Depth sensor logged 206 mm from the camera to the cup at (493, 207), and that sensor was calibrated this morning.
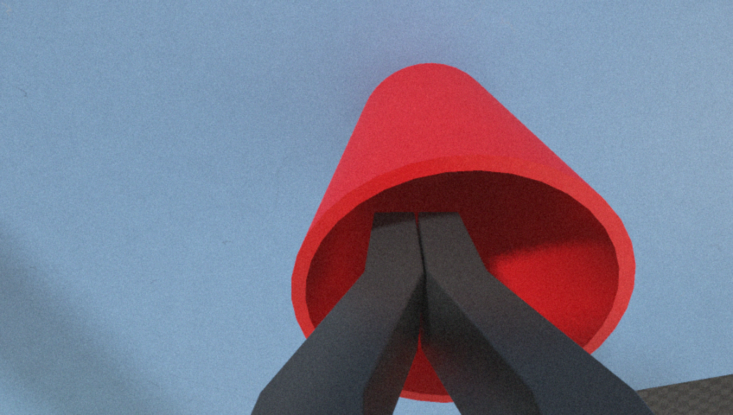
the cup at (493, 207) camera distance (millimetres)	206
